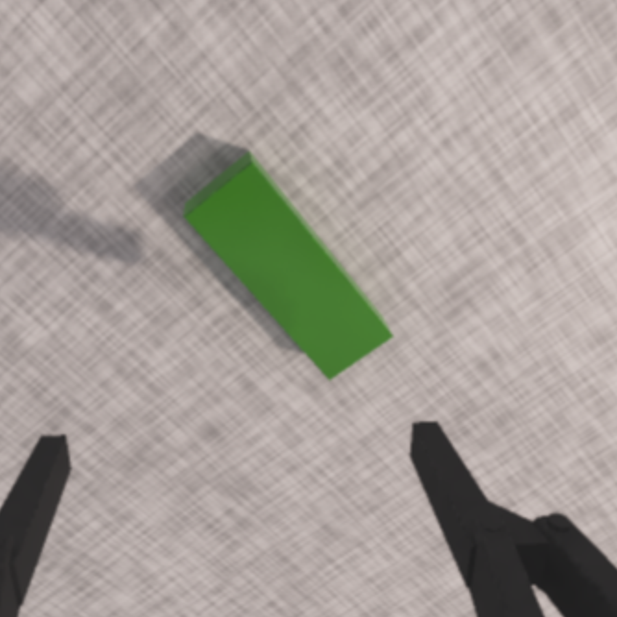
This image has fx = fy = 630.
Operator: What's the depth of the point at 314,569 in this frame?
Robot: about 0.323 m
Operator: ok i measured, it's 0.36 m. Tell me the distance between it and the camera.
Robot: 0.36 m
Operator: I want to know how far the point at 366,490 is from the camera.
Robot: about 0.34 m
